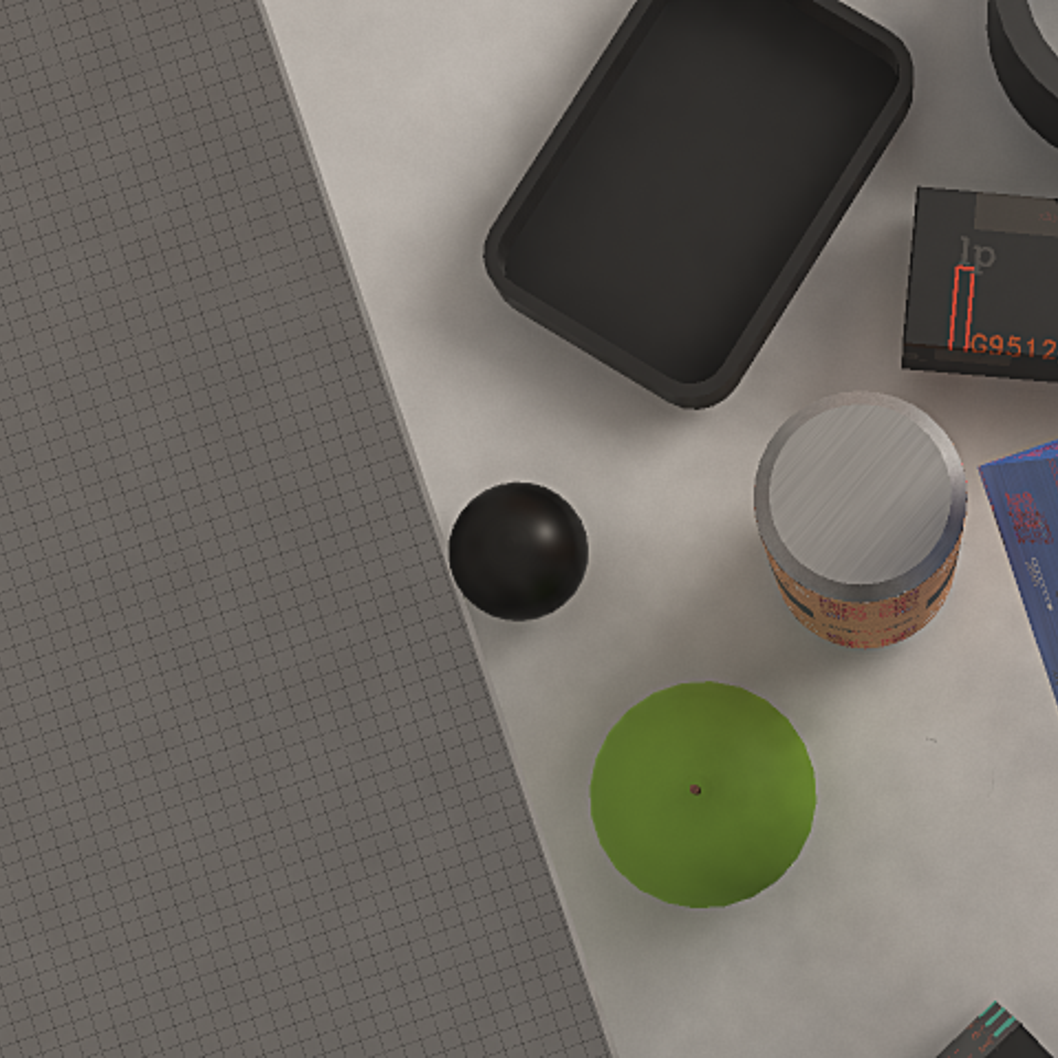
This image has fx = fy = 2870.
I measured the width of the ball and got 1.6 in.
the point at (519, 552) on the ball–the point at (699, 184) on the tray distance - 5.3 in.
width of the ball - 1.6 in.
